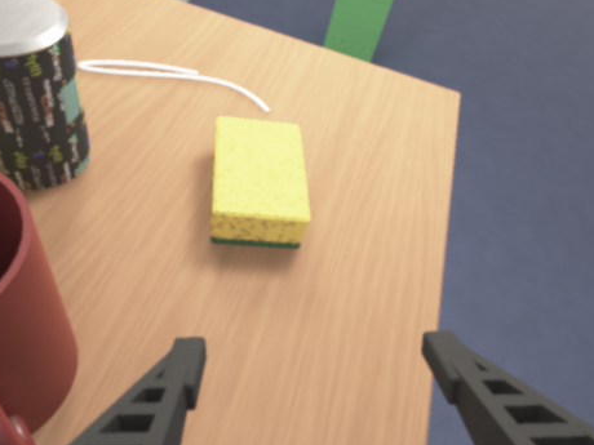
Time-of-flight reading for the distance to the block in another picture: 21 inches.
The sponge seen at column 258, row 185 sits 12.6 inches from the camera.
